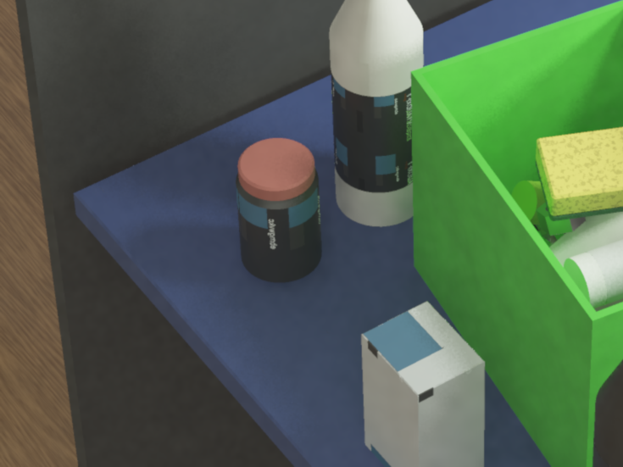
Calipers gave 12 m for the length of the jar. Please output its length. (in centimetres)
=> About 12cm, going by the photo. Is 12 m a typo?
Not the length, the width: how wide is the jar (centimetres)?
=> 7cm
